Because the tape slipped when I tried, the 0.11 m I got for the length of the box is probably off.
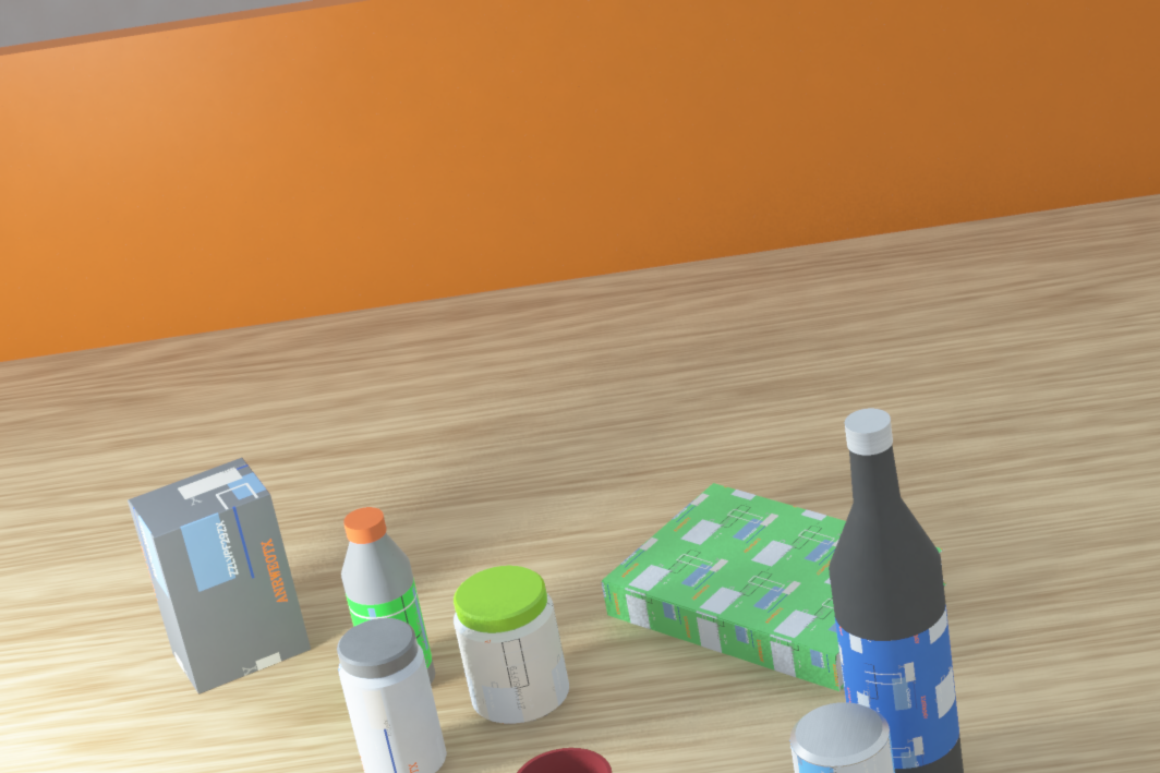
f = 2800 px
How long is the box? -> Roughly 0.16 m.
